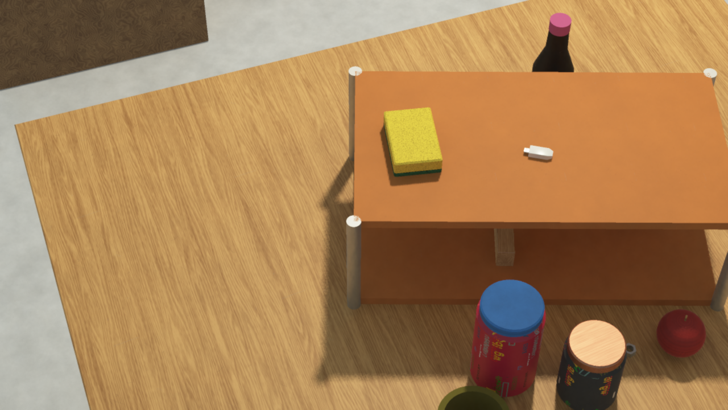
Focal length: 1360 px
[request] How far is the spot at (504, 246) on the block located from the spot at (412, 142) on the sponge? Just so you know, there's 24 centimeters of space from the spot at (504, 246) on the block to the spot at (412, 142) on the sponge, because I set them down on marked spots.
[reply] 24 centimeters
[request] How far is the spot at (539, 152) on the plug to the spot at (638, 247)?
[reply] 26 centimeters
